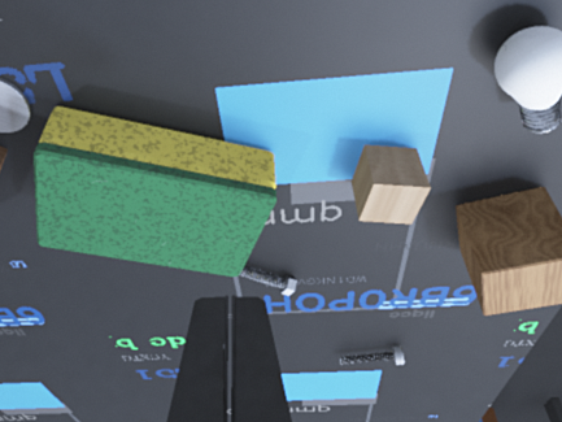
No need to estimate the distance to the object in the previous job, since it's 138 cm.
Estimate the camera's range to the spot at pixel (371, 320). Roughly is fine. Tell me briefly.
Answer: Its depth is about 30 cm.
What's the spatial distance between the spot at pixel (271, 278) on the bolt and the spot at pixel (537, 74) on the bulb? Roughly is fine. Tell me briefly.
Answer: approx 15 cm
